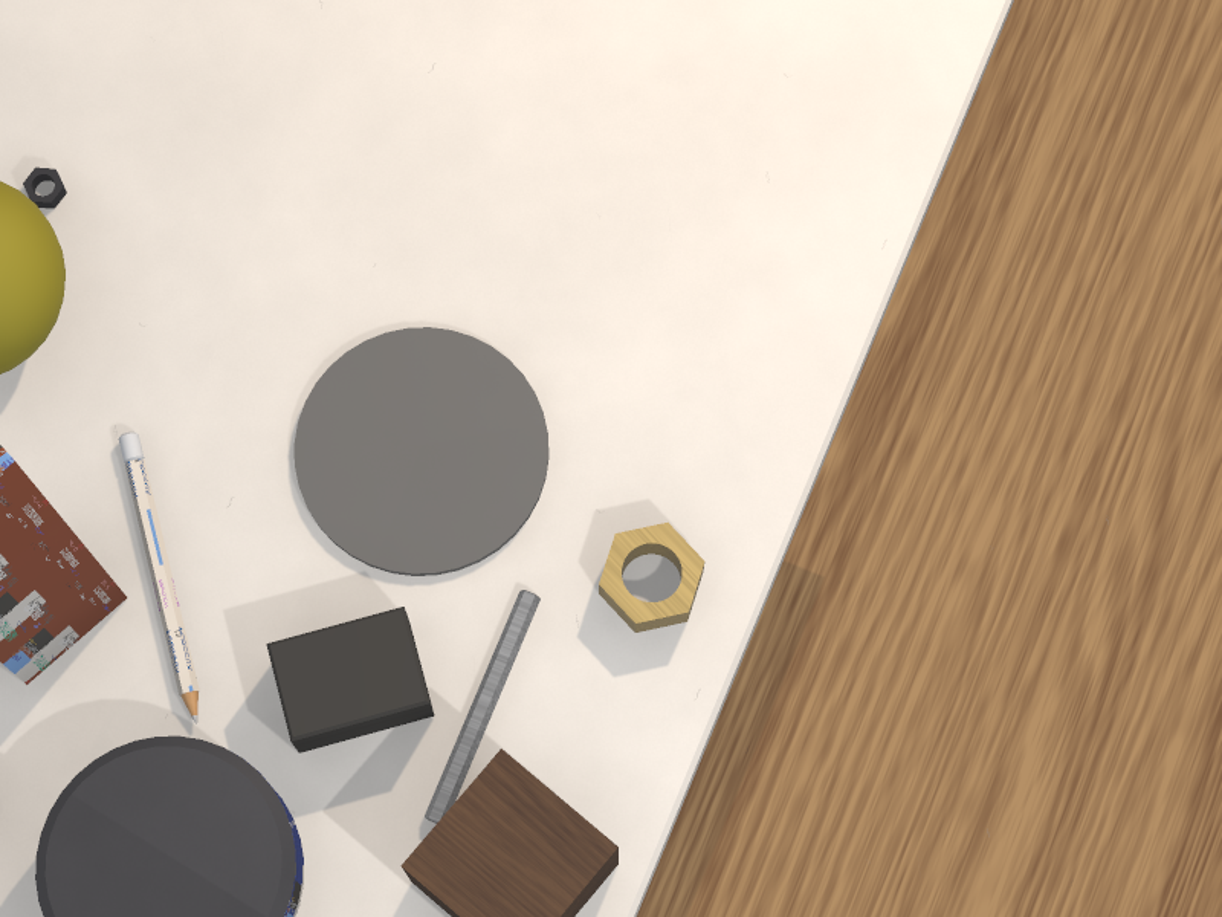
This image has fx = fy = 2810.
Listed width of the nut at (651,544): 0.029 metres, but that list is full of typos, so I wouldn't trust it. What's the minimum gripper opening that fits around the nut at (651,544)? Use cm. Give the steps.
Distance from the camera ≈ 95.6 cm
Edge pixels: (605, 563), (695, 591)
Size in pixels = sqrt((695 - 605)^2 + (591 - 563)^2) = 94 px
Actual size = distance from the camera * size in pixels / focal length = 95.6 * 94 / 2810 = 3.2 cm
